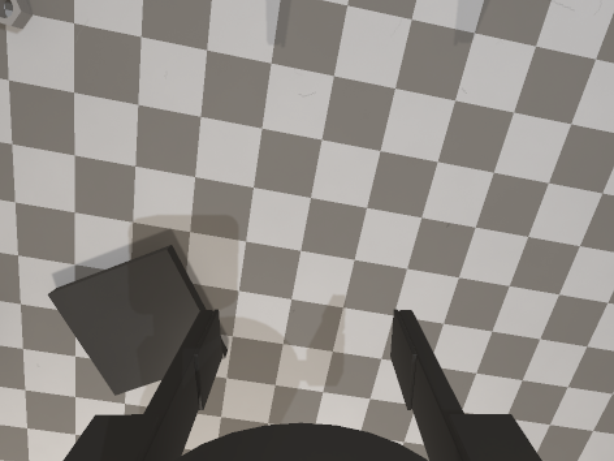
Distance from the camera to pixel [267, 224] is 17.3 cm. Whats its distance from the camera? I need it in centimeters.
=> 17.3 cm
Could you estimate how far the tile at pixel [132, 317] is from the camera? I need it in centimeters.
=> 18.1 cm
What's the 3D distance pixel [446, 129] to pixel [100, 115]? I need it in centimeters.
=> 14.7 cm
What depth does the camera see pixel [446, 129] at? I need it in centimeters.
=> 16 cm
